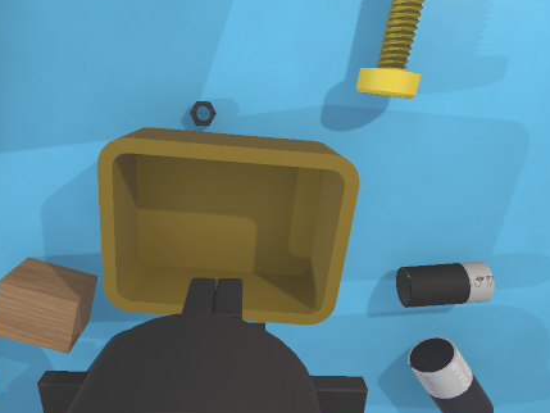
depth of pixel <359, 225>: 25.9 cm.
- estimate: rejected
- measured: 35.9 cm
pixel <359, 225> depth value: 35.9 cm.
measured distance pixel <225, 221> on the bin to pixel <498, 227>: 24.2 cm.
